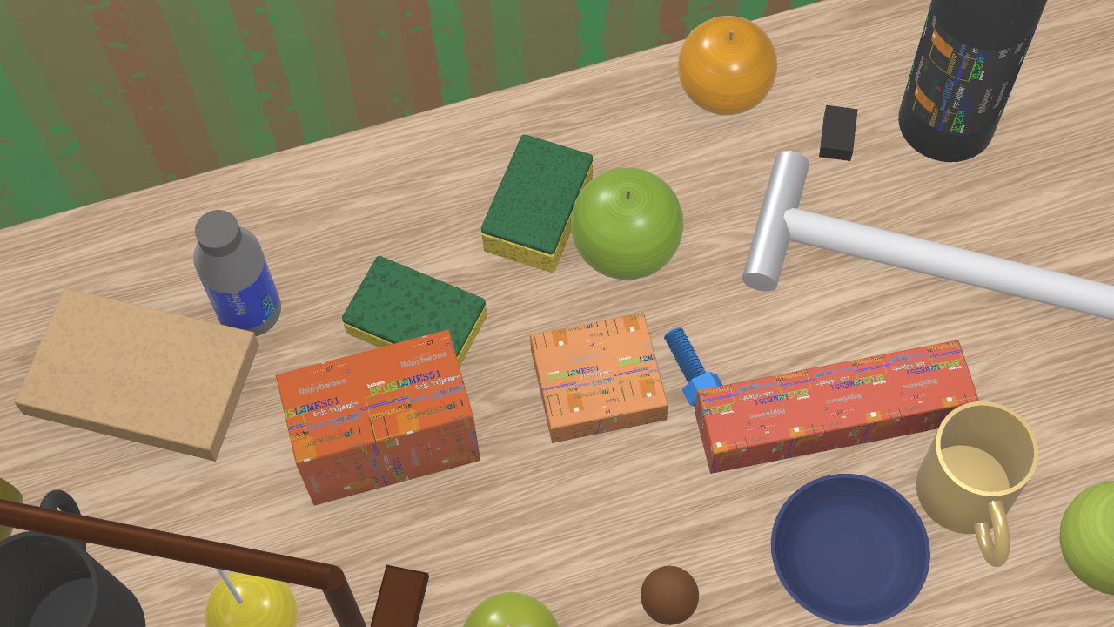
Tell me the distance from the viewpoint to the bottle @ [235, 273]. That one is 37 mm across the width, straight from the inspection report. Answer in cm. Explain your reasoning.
Physical size ≈ 3.7 cm (your figure)
Edge pixels: (203, 286), (265, 260)
Size in pixels = sqrt((265 - 203)^2 + (286 - 260)^2) = 67 px
Focal length ≈ 1690 px
Distance = focal length * physical size / size in pixels = 1690 * 3.7 / 67 = 93.3 cm
